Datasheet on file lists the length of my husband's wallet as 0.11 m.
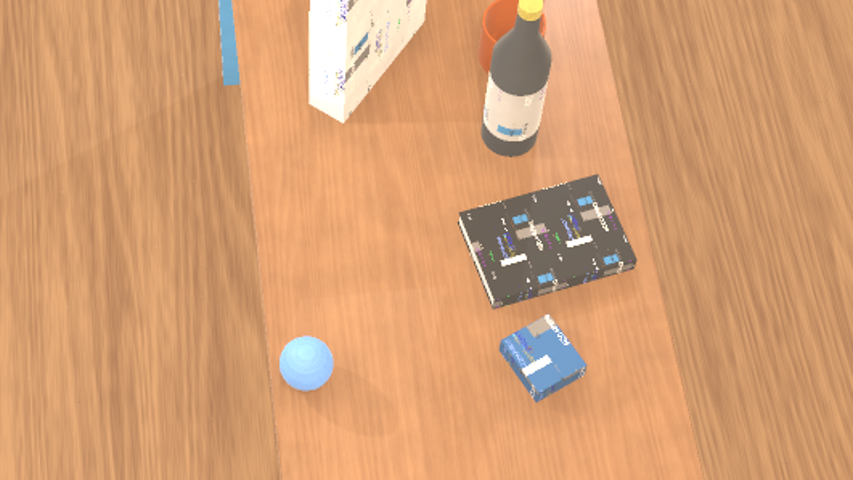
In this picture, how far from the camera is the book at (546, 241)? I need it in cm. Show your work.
Actual span ≈ 19.8 cm
Edge pixels: (474, 261), (617, 220)
Apparent span = √((617 - 474)² + (261 - 220)²) = 149 px
Focal length ≈ 1990 px
Depth = focal length · actual span / apparent span = 1990 · 19.8 / 149 = 264.4 cm
